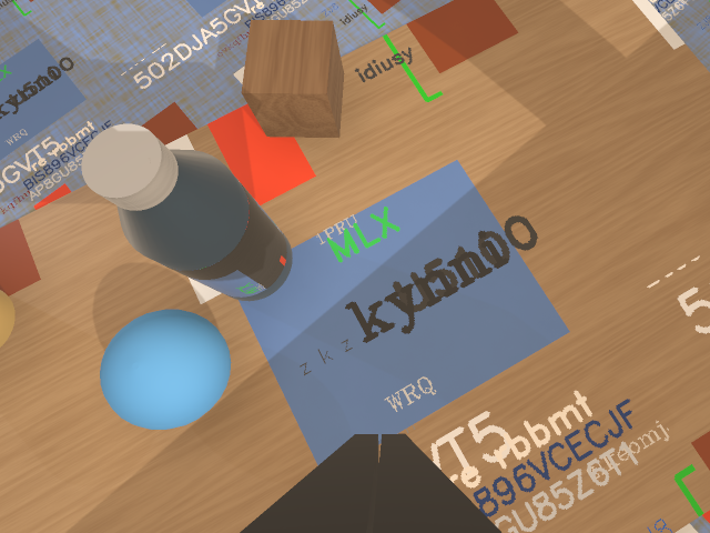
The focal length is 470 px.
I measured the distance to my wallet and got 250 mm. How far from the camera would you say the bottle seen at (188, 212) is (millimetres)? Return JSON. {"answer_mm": 202}
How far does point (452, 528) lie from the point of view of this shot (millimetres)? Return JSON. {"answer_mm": 85}
